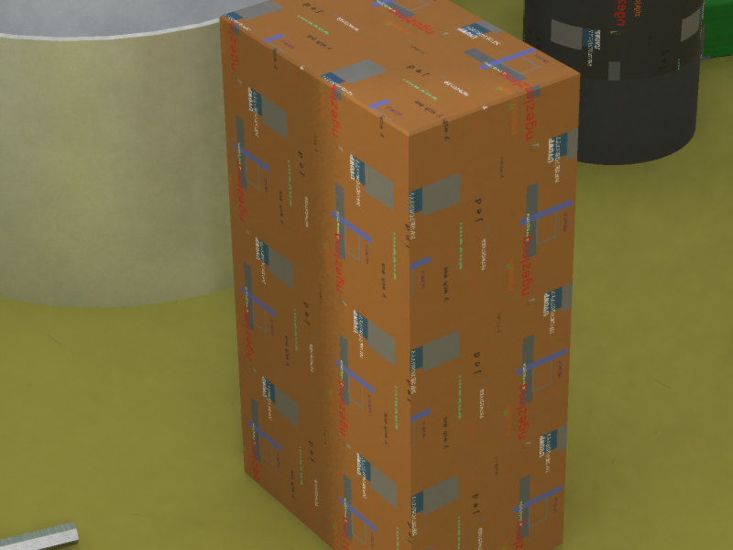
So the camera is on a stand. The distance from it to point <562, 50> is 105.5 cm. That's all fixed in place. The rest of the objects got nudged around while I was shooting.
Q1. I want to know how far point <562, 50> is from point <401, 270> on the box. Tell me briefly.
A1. Straight line: 35 cm.

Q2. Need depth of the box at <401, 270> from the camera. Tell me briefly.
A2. 73 cm.

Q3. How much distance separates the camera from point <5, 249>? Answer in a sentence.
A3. The depth is 97.1 cm.

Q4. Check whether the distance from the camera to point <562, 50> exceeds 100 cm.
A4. Yes

